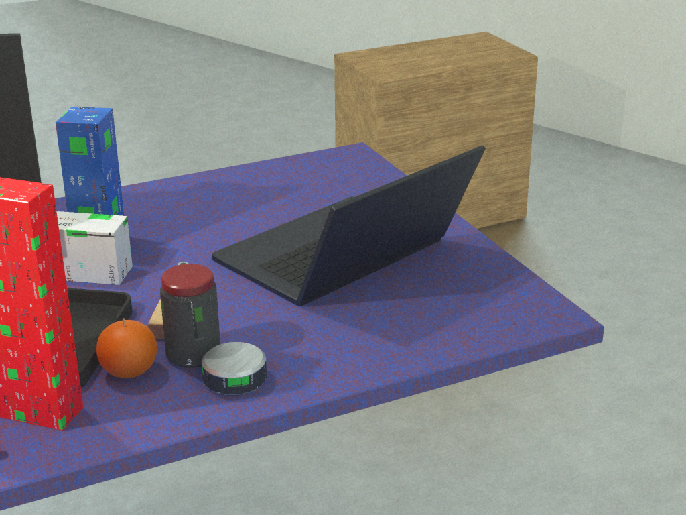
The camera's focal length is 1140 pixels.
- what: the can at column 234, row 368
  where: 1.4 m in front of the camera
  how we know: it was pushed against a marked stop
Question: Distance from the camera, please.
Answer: 1.4 m

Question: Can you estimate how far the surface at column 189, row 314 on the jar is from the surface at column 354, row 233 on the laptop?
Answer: 0.3 m

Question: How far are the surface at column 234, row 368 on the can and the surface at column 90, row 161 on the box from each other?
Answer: 0.5 m

